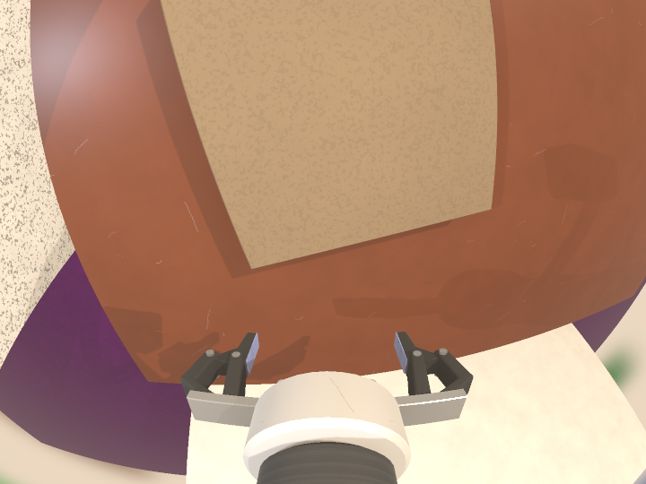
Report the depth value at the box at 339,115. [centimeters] 13.9 cm.
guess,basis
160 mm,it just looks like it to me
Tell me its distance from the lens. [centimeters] 13.9 cm.
